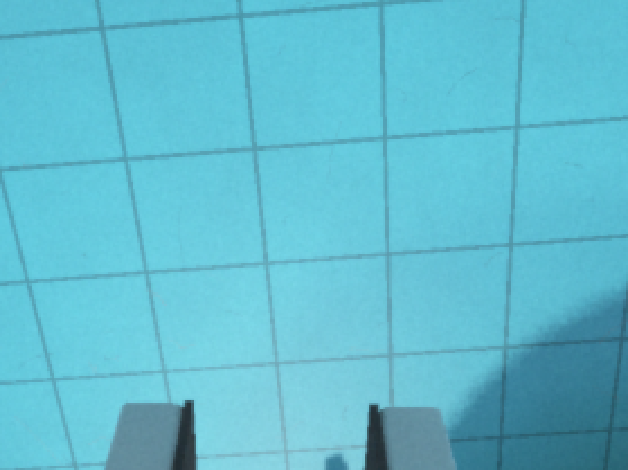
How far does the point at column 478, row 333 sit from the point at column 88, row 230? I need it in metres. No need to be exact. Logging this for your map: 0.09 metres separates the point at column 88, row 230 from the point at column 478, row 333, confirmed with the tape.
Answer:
0.09 metres
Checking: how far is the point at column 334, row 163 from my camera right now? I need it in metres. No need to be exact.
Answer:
0.16 metres
